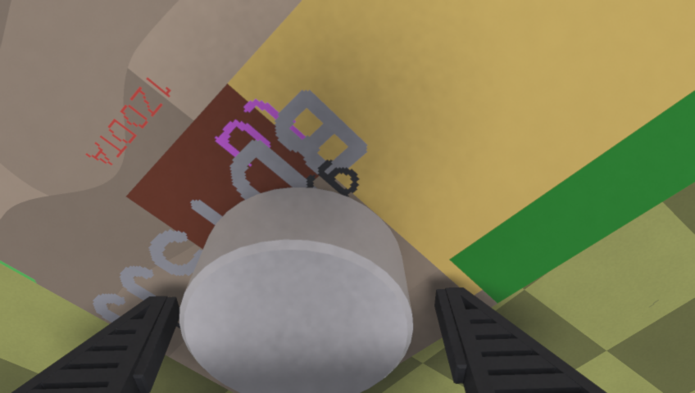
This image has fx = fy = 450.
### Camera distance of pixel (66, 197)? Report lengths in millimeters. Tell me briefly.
The camera sees pixel (66, 197) at a depth of 106 mm.

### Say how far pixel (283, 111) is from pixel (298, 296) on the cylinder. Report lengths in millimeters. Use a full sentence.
As the crow flies, pixel (298, 296) on the cylinder to pixel (283, 111) is 39 mm.

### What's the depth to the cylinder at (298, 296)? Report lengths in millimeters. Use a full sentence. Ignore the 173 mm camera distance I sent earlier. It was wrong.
In camera coordinates, the cylinder at (298, 296) has a depth of 93 mm.

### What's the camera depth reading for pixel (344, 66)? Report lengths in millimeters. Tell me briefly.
Pixel (344, 66) is at a depth of 91 mm.

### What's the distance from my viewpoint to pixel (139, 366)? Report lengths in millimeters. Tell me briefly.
Pixel (139, 366) is at a depth of 93 mm.

